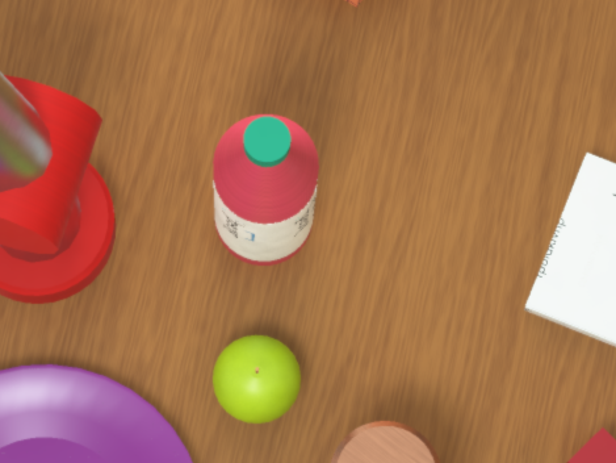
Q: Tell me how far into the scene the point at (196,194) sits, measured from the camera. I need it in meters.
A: 1.85
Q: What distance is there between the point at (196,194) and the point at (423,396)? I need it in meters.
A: 0.22
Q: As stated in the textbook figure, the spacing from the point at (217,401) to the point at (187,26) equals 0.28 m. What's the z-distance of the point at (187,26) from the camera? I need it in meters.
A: 1.91
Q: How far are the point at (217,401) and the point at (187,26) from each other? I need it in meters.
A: 0.28
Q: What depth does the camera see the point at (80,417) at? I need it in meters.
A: 1.83
